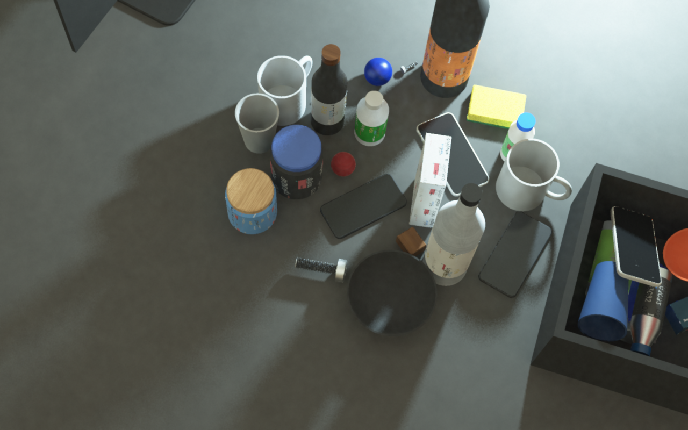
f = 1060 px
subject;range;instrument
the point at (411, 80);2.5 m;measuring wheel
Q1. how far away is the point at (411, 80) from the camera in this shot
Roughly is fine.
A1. 2.5 m from the camera.

